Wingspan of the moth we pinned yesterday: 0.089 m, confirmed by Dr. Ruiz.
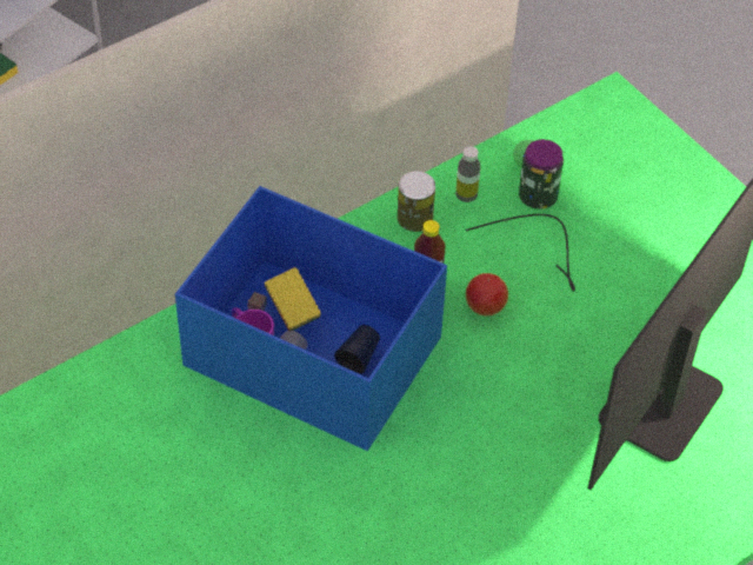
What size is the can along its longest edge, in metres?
~0.12 m.

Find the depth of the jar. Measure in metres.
~3.43 m.

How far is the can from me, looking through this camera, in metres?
~3.4 m.

